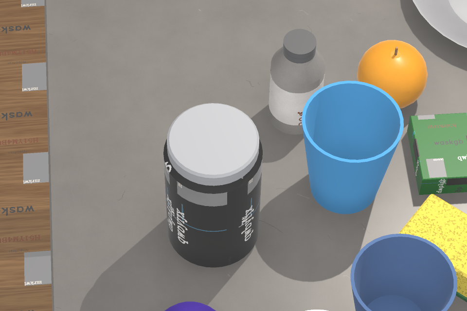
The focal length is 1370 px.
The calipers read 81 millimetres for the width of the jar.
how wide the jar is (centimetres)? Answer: 8.1 cm
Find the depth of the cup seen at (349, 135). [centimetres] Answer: 127.2 cm
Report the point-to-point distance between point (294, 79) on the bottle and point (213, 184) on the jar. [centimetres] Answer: 17.6 cm
